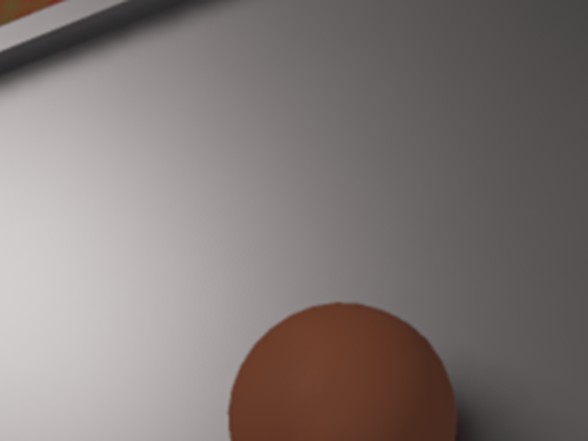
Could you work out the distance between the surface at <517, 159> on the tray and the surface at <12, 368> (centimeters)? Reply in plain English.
The segment joining the surface at <517, 159> on the tray and the surface at <12, 368> has a length of 12.1 cm.
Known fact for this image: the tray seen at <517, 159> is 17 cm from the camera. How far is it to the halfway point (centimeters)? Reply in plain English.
Going by the figure you gave, it's 8.5 cm.
